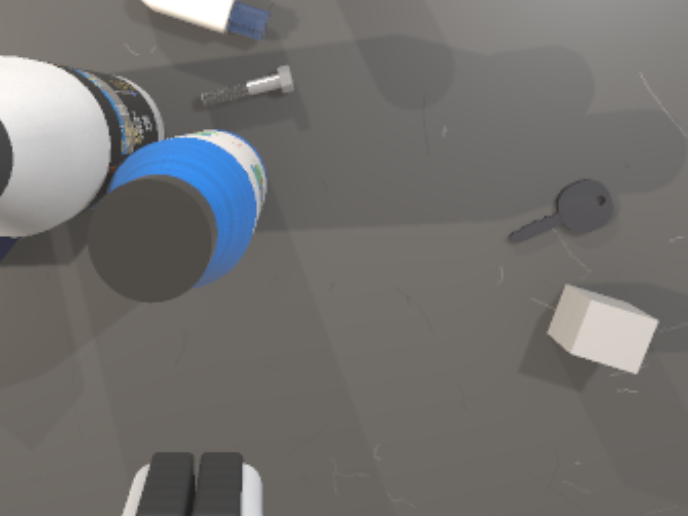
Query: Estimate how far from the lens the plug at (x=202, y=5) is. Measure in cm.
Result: 28.4 centimeters
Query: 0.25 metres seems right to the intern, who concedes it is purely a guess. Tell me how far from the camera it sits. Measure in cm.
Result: 28.4 centimeters
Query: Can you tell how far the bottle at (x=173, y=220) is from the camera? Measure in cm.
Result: 16.9 centimeters
